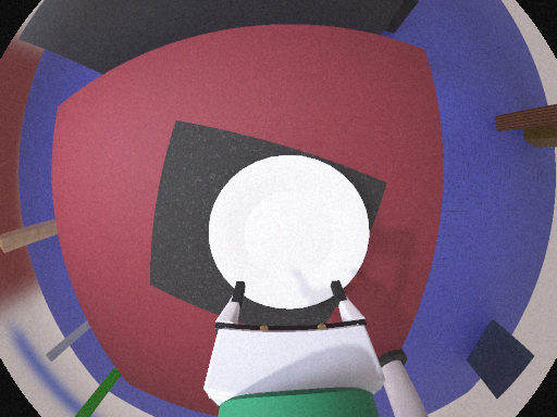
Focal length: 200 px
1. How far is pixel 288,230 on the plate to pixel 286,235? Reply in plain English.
Close to 7mm.
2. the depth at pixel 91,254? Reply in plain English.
Estimated at 298mm.
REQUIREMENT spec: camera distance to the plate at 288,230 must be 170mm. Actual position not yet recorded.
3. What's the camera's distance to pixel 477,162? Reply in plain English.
About 864mm from the camera.
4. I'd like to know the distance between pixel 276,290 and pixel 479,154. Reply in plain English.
Looks like 1655mm.
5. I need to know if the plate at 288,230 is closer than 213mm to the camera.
No.
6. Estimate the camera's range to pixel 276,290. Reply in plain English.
Approximately 269mm.
